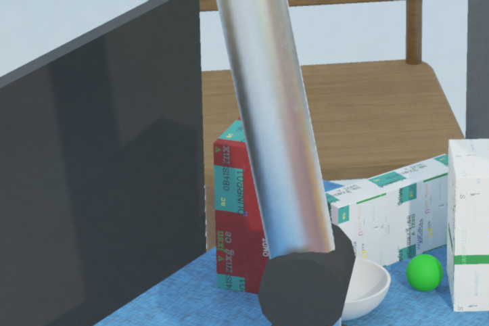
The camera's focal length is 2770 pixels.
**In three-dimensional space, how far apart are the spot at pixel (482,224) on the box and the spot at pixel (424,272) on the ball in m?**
The straight-line distance between the spot at pixel (482,224) on the box and the spot at pixel (424,272) on the ball is 0.1 m.

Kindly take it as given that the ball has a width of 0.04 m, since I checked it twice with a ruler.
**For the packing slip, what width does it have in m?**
The span of the ball from edge to edge is 0.04 m.

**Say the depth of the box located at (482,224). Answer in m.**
Relative to the camera, the box located at (482,224) sits at a depth of 2.96 m.

